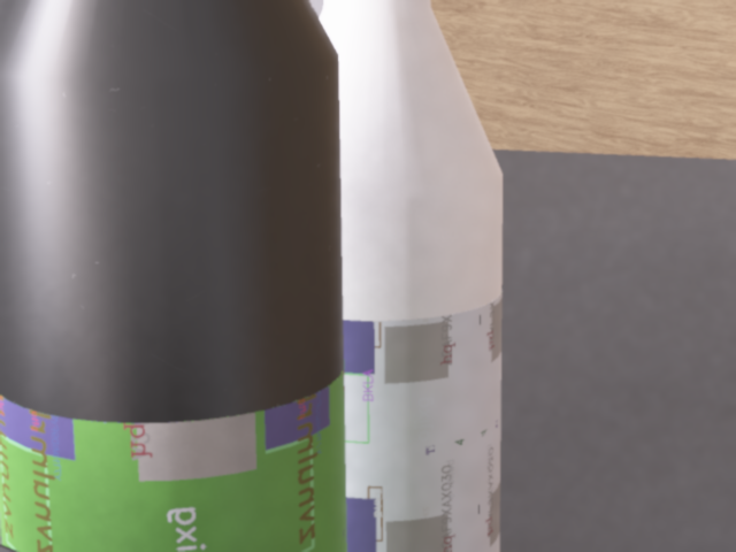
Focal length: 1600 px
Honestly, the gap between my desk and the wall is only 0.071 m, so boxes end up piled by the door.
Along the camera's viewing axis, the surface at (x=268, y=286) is 0.365 m out.
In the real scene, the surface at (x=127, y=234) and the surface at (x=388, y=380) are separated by 0.137 m, point to point.
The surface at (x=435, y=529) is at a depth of 0.483 m.
